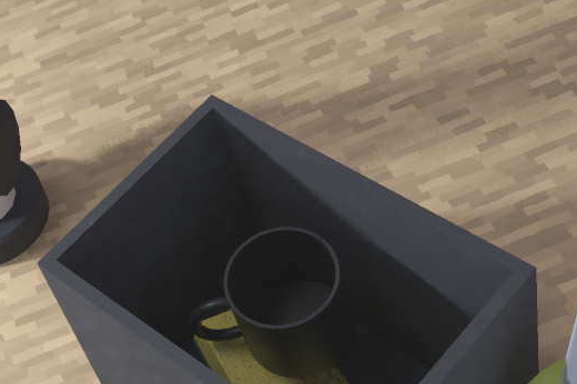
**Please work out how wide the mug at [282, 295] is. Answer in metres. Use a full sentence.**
The physical width of the mug at [282, 295] comes out to 0.113 metres.

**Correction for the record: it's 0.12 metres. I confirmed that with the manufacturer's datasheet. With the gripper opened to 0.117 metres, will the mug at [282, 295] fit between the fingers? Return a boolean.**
False

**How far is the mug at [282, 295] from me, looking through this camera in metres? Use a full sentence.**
The range from the camera to the mug at [282, 295] is 1.108 metres.

